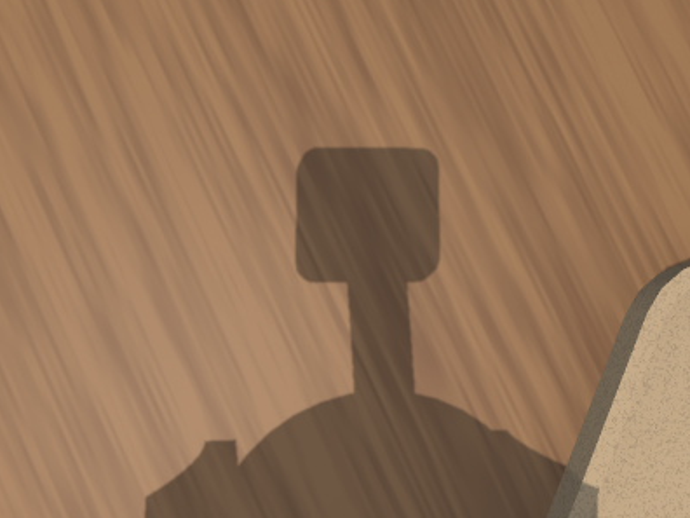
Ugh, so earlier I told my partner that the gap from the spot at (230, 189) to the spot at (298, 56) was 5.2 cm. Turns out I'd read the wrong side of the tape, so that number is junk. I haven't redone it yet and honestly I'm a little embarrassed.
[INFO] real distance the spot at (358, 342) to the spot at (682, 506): 10 cm
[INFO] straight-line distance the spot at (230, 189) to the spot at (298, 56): 4.3 cm
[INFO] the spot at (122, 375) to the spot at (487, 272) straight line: 10.3 cm
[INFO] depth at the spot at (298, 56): 19 cm
